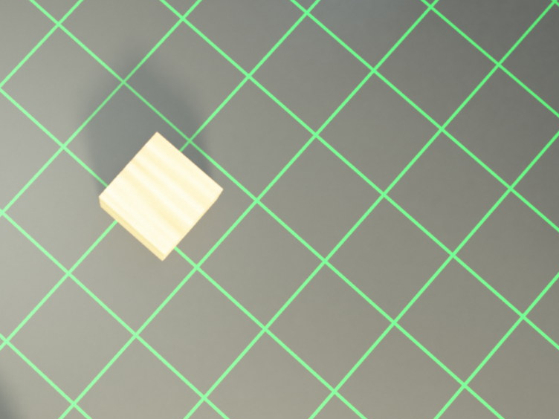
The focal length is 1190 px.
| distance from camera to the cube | 0.433 metres. |
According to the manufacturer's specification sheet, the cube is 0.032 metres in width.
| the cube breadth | 0.032 metres. |
